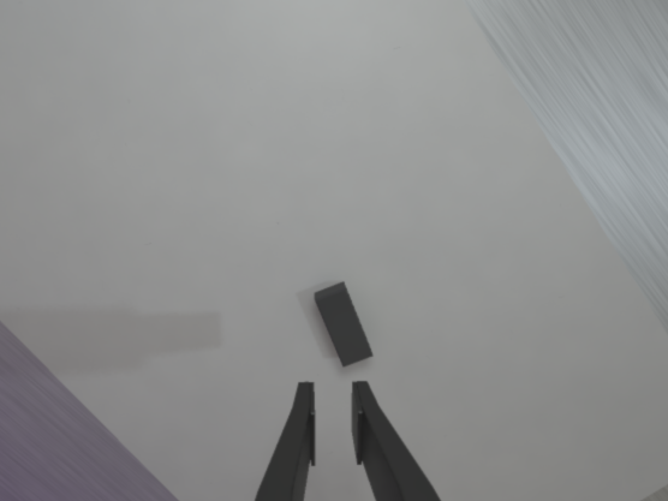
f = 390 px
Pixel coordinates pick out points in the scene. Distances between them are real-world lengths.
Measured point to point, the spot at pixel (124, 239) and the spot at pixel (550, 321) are 26.9 cm apart.
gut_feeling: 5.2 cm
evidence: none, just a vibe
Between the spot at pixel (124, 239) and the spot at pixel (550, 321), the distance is 26.9 cm.
